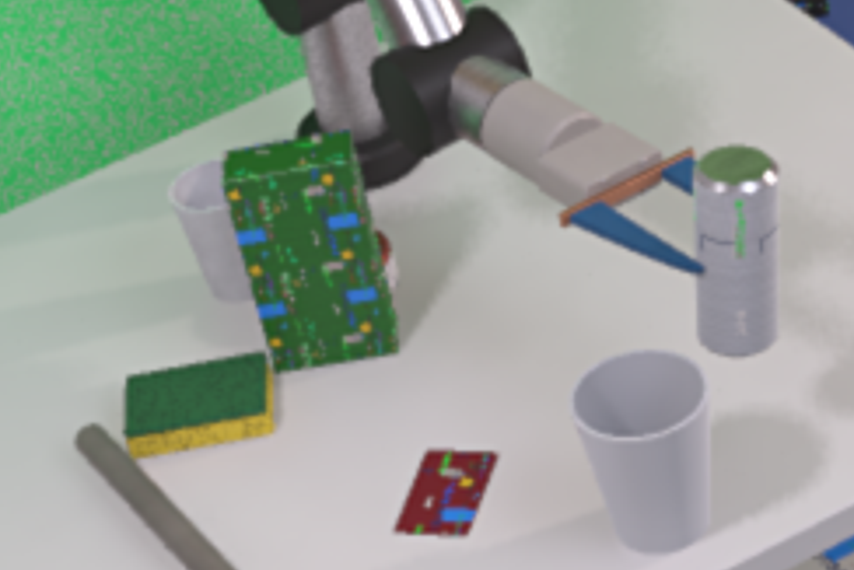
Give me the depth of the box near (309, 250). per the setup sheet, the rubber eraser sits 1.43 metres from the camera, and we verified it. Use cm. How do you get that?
Physical size ≈ 9.6 cm
Edge pixels: (246, 268), (375, 236)
Size in pixels = √((375 − 246)² + (268 − 236)²) = 133 px
Focal length ≈ 2930 px
Depth = focal length × physical size ÷ size in pixels = 2930 × 9.6 ÷ 133 = 211.5 cm
